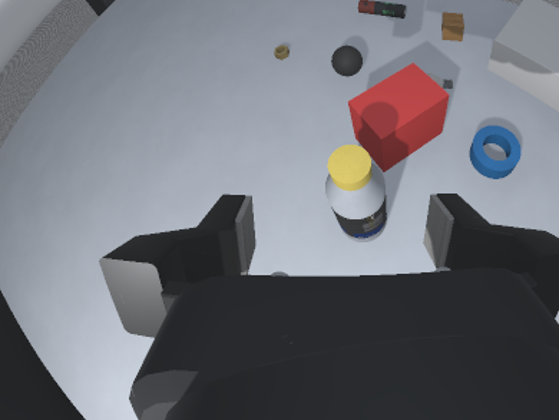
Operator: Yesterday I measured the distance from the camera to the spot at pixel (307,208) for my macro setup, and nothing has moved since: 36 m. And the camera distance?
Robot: I think there's been a mix-up: it looks like 35.9 cm, not 36 m.
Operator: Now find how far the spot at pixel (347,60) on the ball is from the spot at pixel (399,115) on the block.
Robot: 12.6 cm
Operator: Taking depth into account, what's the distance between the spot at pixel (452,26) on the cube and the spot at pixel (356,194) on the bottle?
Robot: 30.2 cm
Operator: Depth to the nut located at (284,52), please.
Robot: 43.8 cm
